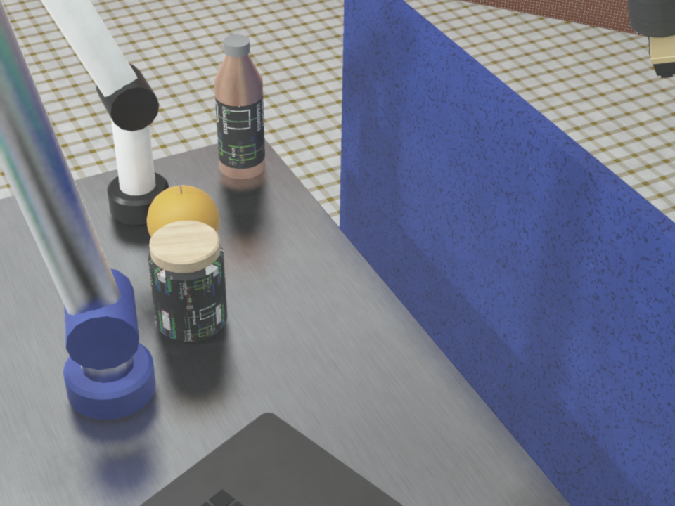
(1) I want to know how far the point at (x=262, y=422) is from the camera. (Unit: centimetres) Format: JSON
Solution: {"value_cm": 105.2}
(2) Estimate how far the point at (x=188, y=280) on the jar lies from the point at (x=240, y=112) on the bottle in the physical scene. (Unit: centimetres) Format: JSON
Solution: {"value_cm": 29.8}
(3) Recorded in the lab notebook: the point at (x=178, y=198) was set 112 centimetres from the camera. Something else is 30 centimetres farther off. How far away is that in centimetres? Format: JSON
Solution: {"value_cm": 142}
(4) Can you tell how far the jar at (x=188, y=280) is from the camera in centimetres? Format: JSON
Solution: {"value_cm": 100.3}
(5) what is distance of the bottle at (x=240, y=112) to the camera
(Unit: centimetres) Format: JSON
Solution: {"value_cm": 121}
